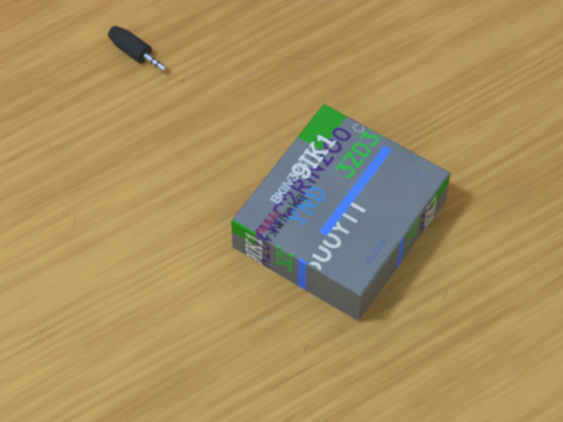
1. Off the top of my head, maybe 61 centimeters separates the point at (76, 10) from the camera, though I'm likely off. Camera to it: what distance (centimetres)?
85.1
